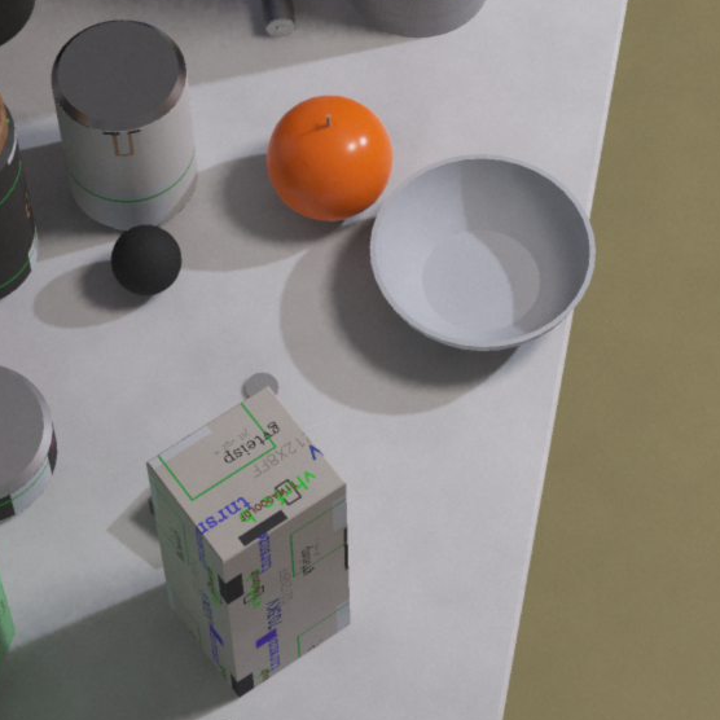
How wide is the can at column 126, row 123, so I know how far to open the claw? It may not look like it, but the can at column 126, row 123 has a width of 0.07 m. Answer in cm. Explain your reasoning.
Actual size = 7.0 cm, as given
Answer: 7.0 cm
